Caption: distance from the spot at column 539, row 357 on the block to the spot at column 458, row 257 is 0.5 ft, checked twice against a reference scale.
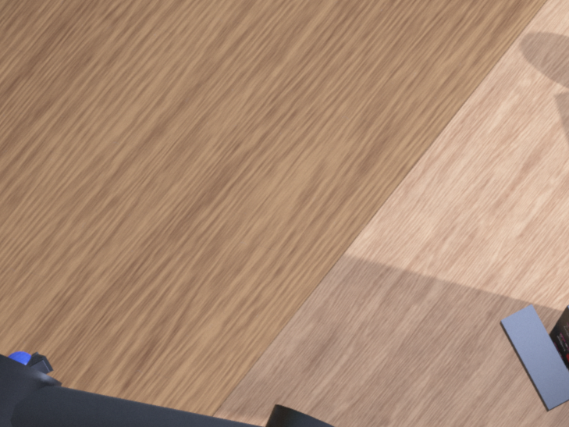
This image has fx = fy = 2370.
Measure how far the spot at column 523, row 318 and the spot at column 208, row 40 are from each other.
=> 3.5 ft
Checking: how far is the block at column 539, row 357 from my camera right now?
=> 8.8 ft
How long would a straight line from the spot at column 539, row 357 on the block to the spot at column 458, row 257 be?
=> 0.5 ft
